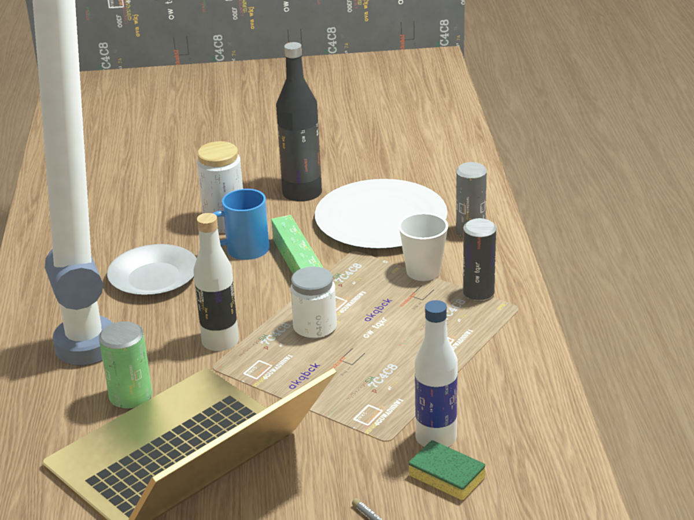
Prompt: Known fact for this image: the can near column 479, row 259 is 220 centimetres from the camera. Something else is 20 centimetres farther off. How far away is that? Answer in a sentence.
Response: It works out to 240 centimetres.

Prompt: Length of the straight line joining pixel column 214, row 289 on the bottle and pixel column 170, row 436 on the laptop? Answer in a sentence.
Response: From pixel column 214, row 289 on the bottle to pixel column 170, row 436 on the laptop it is 25 centimetres.

